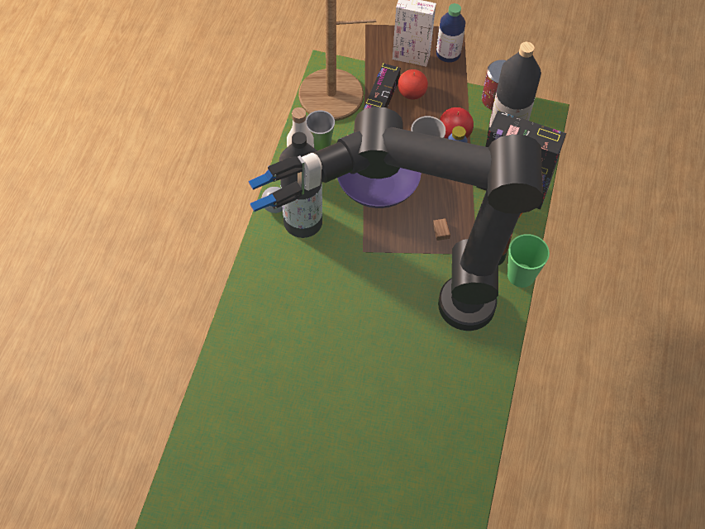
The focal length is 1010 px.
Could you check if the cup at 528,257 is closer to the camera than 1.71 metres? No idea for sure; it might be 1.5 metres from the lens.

No.

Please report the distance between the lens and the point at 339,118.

Approx. 2.42 metres.

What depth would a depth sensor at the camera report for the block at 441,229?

Approx. 2.26 metres.

